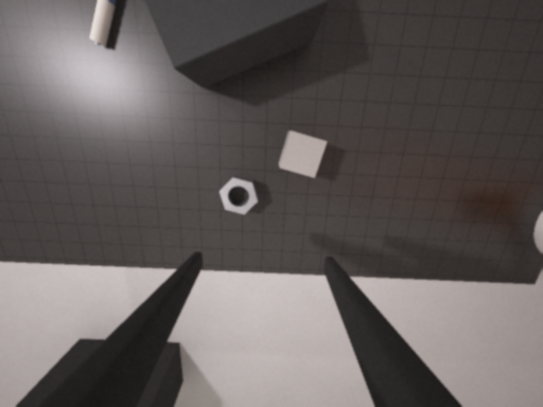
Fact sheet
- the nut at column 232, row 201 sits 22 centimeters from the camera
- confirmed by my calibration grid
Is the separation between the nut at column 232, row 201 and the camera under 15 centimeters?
No.
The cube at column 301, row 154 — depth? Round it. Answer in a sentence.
The depth of the cube at column 301, row 154 is 19 centimeters.
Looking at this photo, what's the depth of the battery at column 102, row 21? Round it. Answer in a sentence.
The range from the camera to the battery at column 102, row 21 is 18 centimeters.
